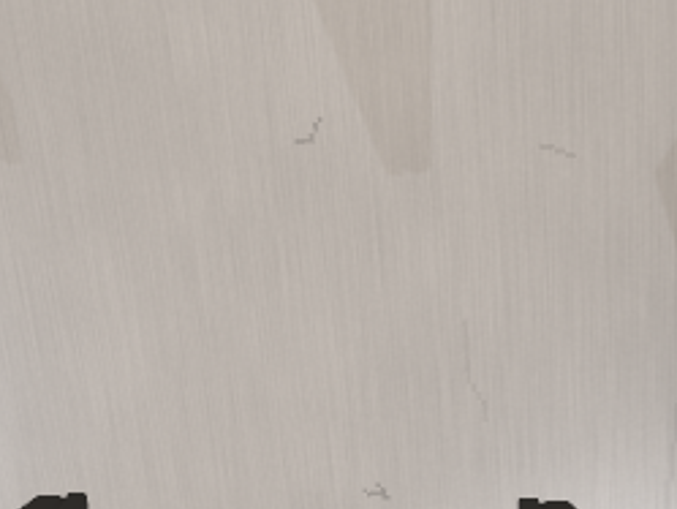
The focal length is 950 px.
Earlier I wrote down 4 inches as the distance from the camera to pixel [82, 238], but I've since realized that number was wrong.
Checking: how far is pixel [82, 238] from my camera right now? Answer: Roughly 6 inches from the viewpoint.
